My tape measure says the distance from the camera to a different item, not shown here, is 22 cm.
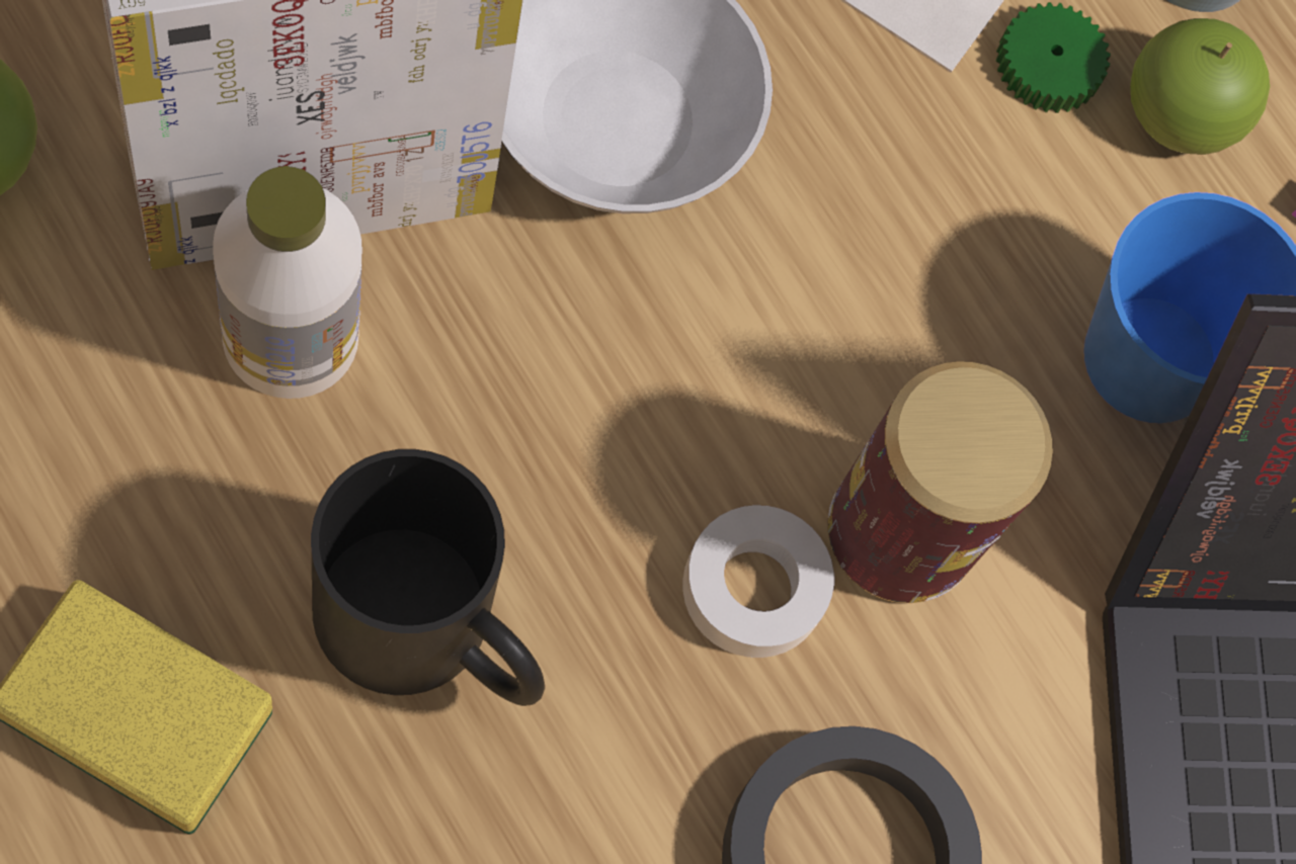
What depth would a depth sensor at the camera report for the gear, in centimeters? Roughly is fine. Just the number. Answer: 111
